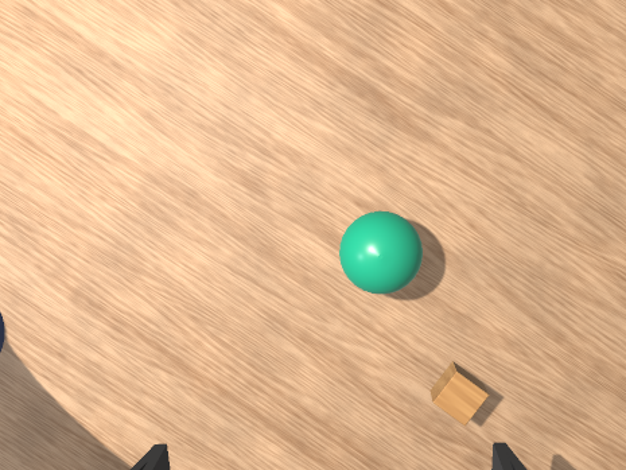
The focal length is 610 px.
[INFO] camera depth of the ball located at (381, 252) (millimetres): 450
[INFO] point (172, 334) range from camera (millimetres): 544
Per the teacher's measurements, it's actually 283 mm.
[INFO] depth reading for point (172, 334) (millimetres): 283
